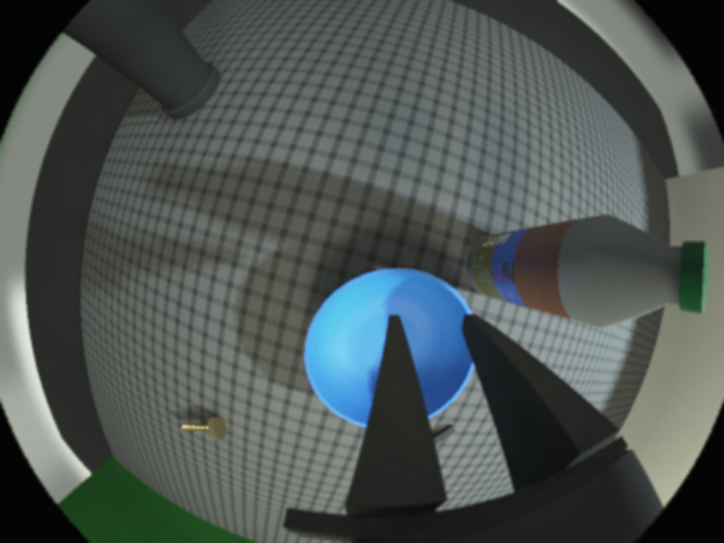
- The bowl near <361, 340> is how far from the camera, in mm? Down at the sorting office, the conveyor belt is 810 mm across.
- approximately 214 mm
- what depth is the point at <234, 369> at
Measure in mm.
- approximately 216 mm
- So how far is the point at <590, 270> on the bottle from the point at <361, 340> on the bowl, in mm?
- approximately 187 mm
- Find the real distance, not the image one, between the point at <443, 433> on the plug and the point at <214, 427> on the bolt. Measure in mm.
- approximately 263 mm
